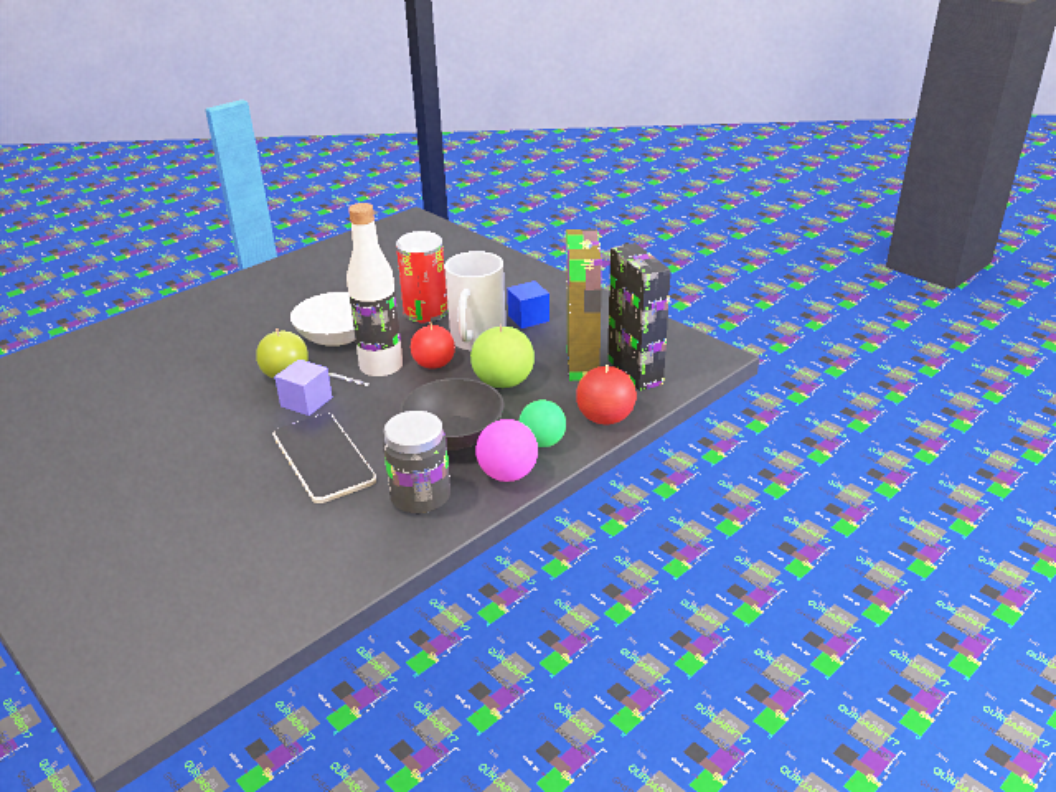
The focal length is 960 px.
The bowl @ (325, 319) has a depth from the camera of 1.415 m.
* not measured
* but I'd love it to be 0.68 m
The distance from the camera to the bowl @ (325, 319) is 1.415 m.
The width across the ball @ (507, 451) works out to 0.066 m.
